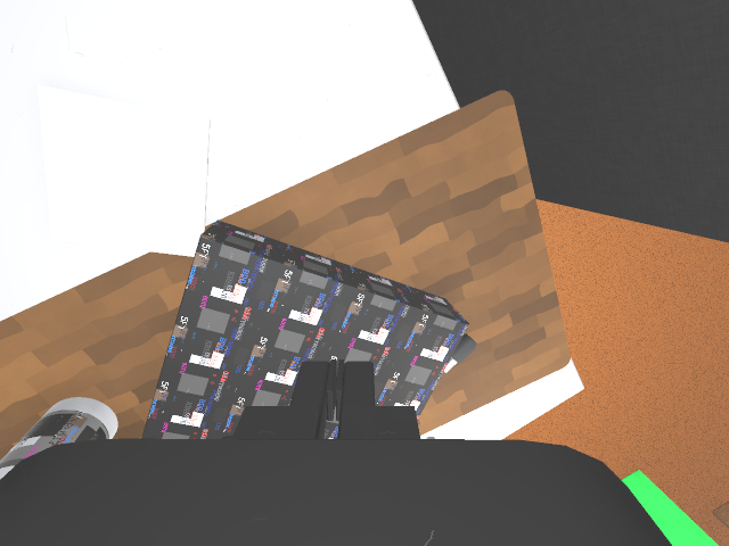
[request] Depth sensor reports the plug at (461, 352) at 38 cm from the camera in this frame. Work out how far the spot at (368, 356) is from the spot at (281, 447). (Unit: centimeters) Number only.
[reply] 24.2
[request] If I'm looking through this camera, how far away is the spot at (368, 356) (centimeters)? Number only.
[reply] 31
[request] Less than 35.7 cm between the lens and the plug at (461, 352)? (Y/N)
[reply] N
